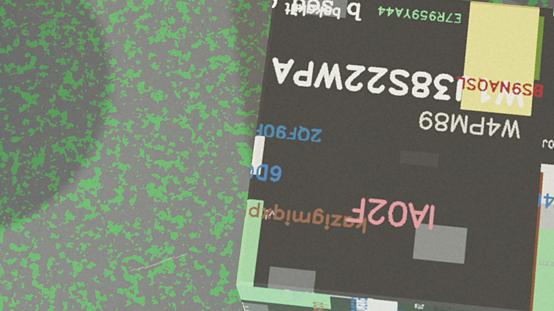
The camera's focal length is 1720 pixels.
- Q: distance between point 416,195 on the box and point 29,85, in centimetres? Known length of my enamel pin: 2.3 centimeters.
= 25.8
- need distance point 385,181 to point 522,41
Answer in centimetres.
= 4.4
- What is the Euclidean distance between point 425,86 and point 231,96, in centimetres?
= 22.2
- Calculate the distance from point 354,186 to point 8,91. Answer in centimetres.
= 25.4
